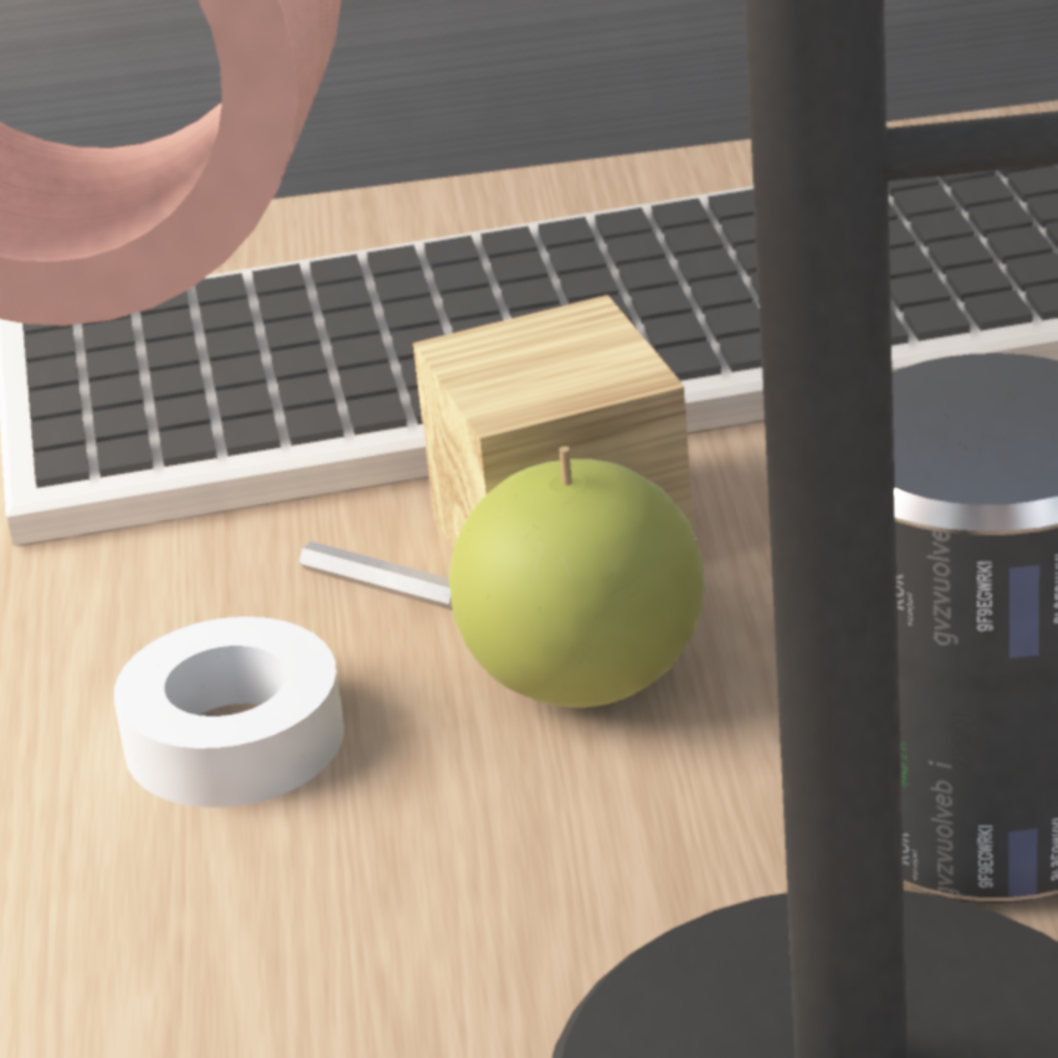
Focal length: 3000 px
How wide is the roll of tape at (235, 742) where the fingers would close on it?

The width of the roll of tape at (235, 742) is 56 mm.

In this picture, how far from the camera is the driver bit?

The driver bit sits 838 mm from the camera.

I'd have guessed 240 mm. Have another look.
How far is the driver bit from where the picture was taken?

The depth at the driver bit is 838 mm.

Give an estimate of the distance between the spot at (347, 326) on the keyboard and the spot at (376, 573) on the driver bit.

The straight-line distance between the spot at (347, 326) on the keyboard and the spot at (376, 573) on the driver bit is 127 mm.

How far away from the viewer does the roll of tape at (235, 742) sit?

The roll of tape at (235, 742) sits 756 mm from the camera.

